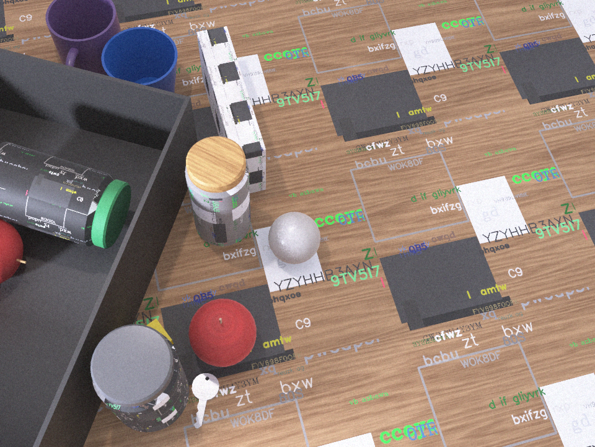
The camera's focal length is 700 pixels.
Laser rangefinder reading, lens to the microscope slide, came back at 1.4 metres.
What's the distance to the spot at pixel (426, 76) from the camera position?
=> It's roughly 0.902 metres from the lens.
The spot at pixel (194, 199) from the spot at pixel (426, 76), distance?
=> It's about 0.377 metres.
